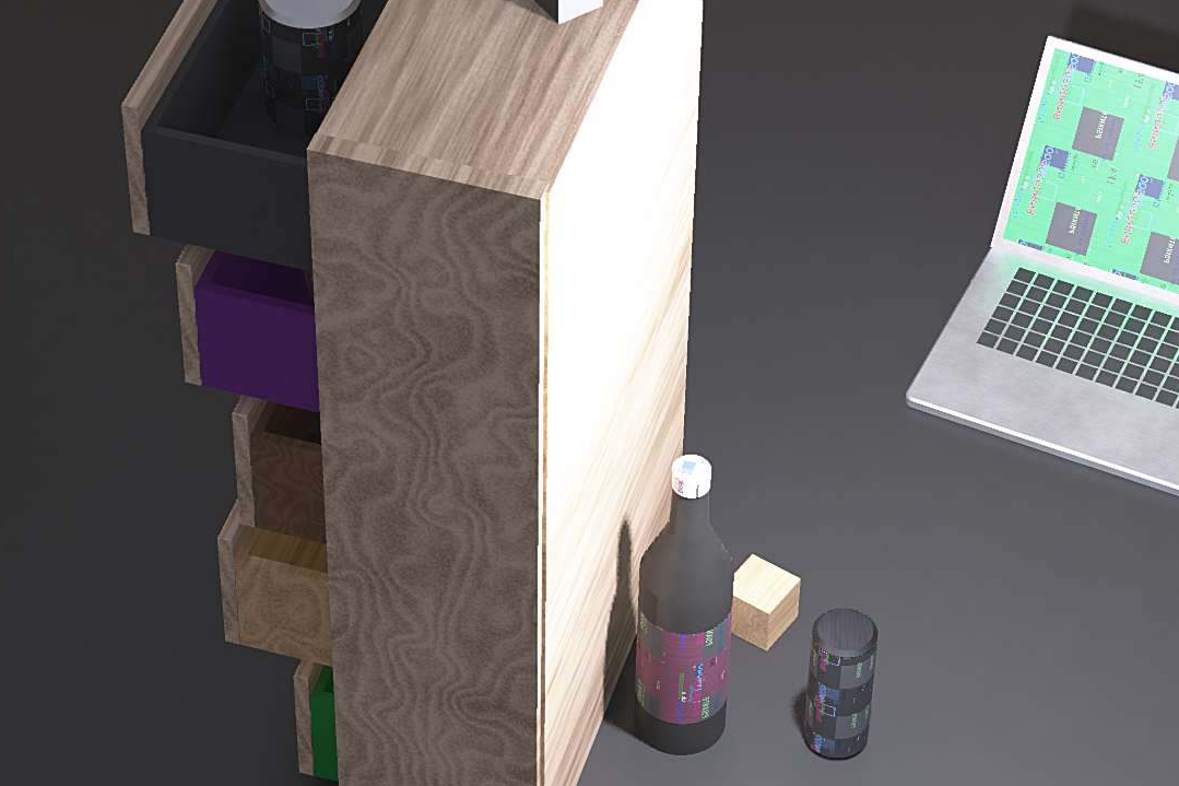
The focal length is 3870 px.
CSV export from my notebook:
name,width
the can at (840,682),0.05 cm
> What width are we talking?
I think there's been a mix-up: it looks like 0.05 m, not 0.05 cm.
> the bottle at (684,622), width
about 0.07 m
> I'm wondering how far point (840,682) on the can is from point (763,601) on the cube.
about 0.15 m
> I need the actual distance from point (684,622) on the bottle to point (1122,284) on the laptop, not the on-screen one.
about 0.71 m
